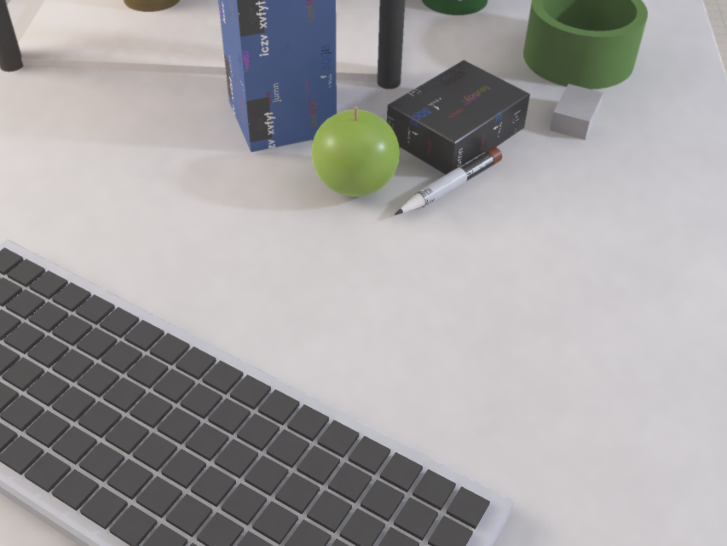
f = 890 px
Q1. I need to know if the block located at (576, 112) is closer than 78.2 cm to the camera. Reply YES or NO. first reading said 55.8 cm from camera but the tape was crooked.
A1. YES

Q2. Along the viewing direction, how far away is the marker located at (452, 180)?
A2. 62.6 cm

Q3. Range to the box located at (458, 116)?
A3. 64.2 cm

